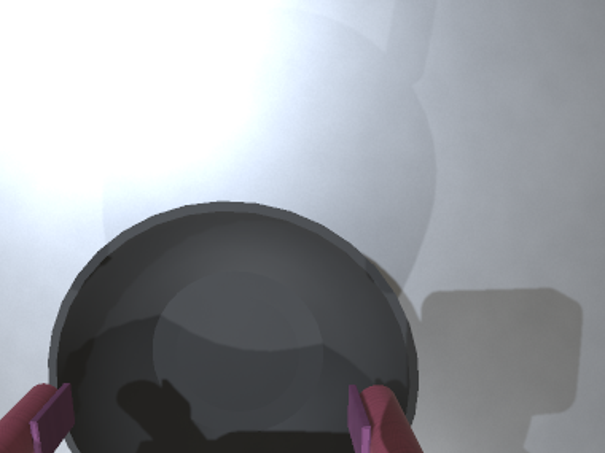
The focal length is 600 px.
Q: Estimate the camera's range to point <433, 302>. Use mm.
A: That's 226 millimetres.
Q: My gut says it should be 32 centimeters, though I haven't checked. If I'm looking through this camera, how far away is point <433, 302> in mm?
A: 226 millimetres or so.
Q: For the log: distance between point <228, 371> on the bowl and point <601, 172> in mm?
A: Close to 167 millimetres.
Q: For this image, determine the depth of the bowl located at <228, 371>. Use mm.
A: Somewhere near 222 millimetres.
